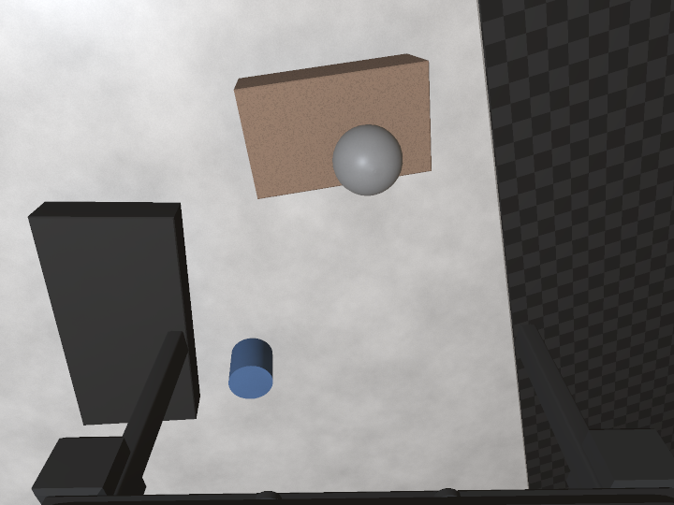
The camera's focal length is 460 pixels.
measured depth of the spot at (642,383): 169.6cm
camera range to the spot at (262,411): 46.8cm
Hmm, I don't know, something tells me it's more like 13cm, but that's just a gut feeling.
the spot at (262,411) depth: 46.8cm
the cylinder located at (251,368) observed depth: 39.3cm
